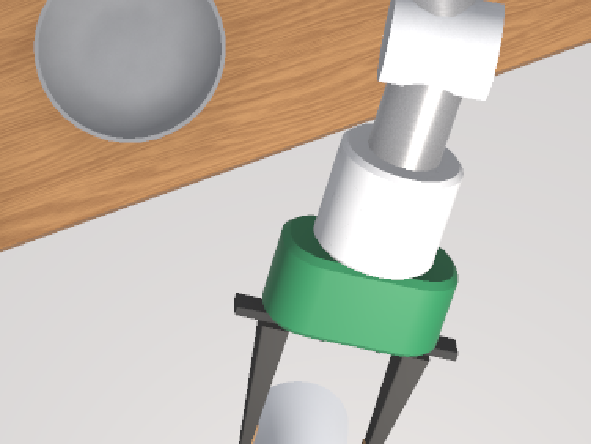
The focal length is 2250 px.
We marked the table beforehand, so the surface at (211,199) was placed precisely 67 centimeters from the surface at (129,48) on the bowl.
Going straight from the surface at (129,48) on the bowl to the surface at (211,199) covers 67 centimeters.
